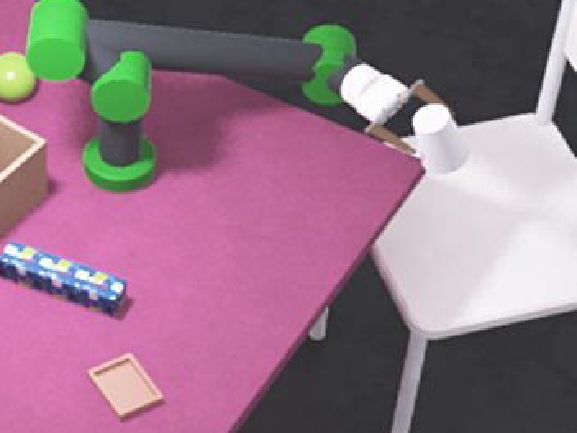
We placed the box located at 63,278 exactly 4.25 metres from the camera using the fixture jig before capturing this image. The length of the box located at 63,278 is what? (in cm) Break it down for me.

Distance = 425.0 cm (as stated)
Opposite edges: (1, 256), (123, 299)
Span in pixels = √((123 − 1)² + (299 − 256)²) = 129 px
Focal length ≈ 2080 px
True span = distance × span in pixels / focal length = 425.0 × 129 / 2080 = 26.4 cm
